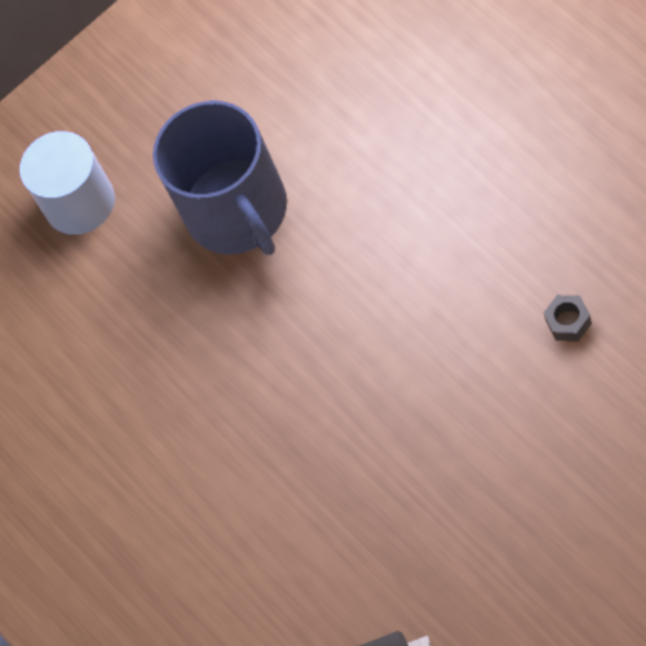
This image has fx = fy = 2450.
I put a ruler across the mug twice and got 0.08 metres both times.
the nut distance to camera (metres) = 1.81
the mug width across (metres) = 0.08
